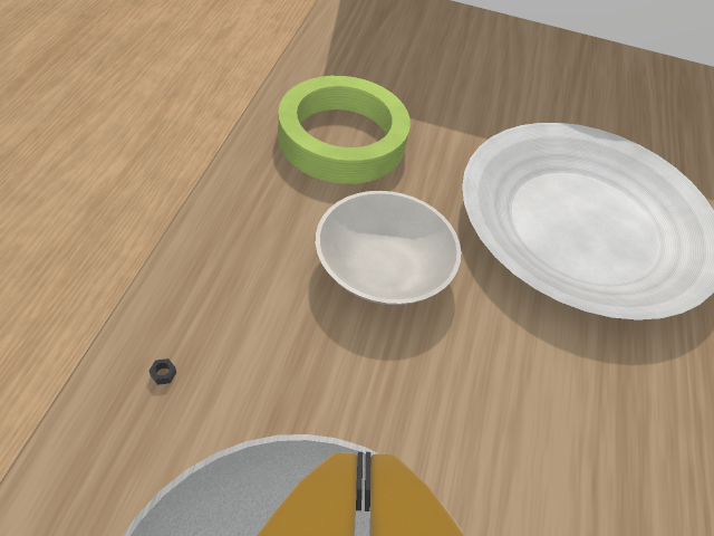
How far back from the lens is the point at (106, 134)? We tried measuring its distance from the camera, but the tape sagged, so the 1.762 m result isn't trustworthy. 1.358 m
